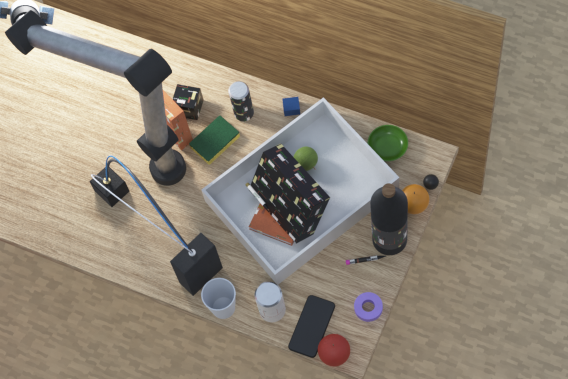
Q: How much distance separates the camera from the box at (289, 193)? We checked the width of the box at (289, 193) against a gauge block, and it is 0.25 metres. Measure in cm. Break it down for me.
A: Real span = 25.0 cm (given)
Opposite edges: (259, 161), (317, 225)
Apparent span = sqrt((317 - 259)^2 + (225 - 161)^2) = 86 px
Focal length: about 1330 px
Depth = focal length * real span / apparent span = 1330 * 25.0 / 86 = 386.6 cm
